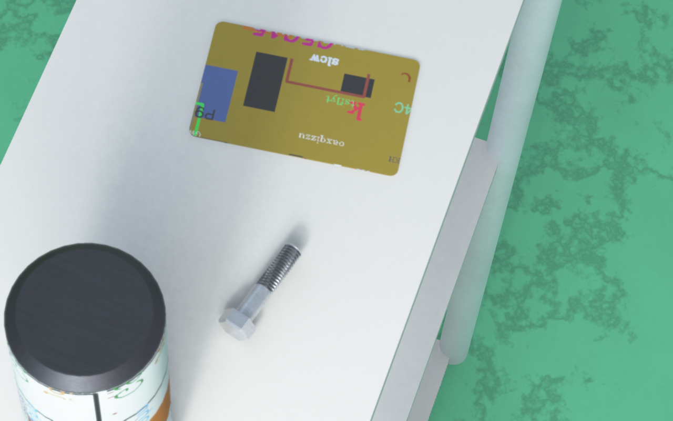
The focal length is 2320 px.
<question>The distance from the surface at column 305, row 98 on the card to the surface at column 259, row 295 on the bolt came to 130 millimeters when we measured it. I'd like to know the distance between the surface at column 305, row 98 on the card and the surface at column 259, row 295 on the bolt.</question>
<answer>130 millimeters</answer>
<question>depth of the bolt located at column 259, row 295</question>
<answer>1253 millimeters</answer>
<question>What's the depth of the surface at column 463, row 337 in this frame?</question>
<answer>2098 millimeters</answer>
